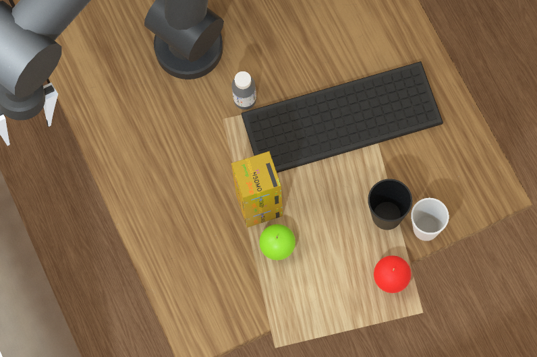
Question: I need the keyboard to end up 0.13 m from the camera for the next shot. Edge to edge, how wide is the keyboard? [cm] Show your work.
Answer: Distance from the camera ≈ 268.6 cm
Edge pixels: (332, 87), (351, 150)
Apparent size = √((351 - 332)² + (150 - 87)²) = 66 px
Focal length ≈ 1430 px
Real size = distance from the camera × apparent size / focal length = 268.6 × 66 / 1430 = 12.4 cm
